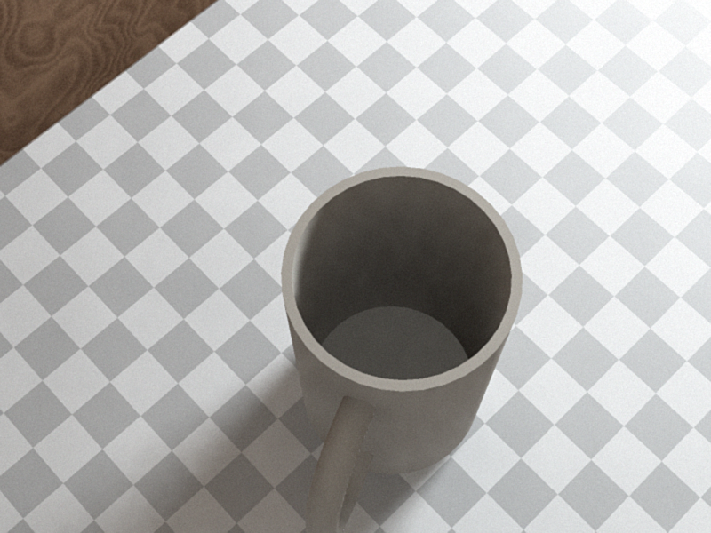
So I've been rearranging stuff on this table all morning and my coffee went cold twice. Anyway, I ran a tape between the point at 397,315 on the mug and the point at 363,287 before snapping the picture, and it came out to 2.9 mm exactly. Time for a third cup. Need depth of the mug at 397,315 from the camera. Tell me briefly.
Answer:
Close to 40.1 cm.
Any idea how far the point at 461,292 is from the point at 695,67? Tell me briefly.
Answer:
Close to 16.8 cm.
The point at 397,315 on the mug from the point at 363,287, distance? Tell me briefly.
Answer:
Roughly 2.9 cm. The 2.9 mm figure must have the wrong number or unit.
